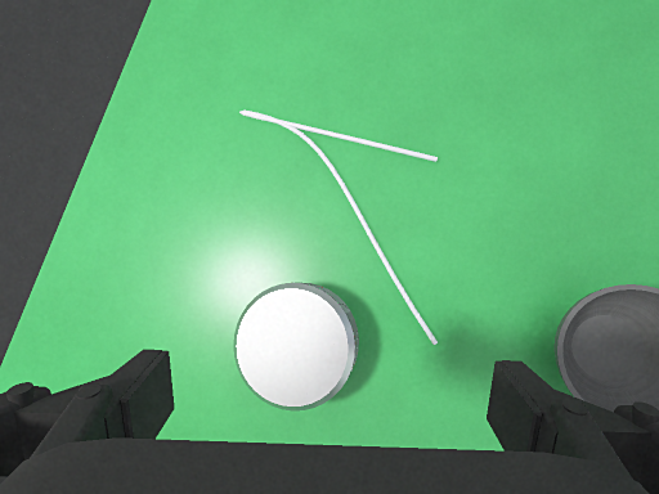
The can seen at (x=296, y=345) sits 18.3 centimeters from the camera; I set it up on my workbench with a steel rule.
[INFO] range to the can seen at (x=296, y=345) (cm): 18.3
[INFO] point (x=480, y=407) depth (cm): 19
